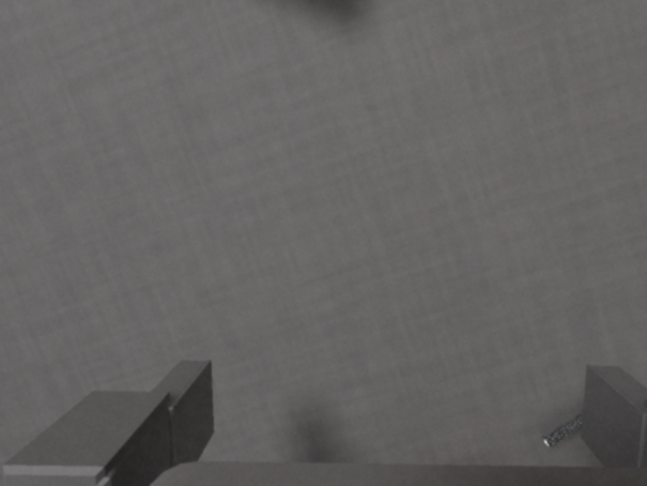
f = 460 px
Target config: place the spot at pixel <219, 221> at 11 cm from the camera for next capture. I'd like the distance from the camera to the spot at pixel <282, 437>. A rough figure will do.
Approx. 18 cm

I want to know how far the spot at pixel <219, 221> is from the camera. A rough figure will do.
Approx. 17 cm

